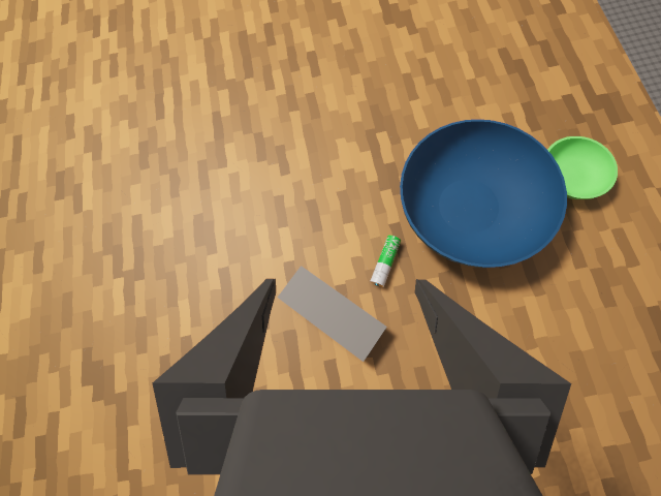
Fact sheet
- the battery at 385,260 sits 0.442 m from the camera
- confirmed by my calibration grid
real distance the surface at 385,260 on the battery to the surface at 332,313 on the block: 0.094 m
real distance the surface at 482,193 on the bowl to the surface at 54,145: 0.653 m
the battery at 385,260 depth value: 0.442 m
